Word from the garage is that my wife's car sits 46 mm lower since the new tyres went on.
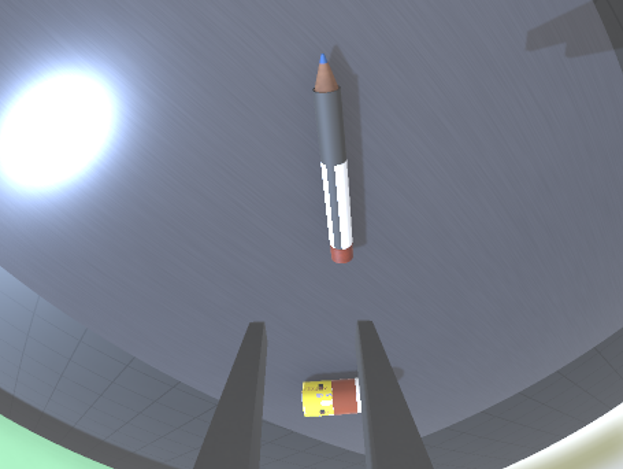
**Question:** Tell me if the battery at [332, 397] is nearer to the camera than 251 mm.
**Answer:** nope

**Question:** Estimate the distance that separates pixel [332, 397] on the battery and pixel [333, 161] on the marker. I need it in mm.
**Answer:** approximately 220 mm

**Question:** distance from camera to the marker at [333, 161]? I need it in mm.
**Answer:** approximately 191 mm

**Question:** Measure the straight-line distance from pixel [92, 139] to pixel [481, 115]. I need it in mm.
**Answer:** approximately 218 mm

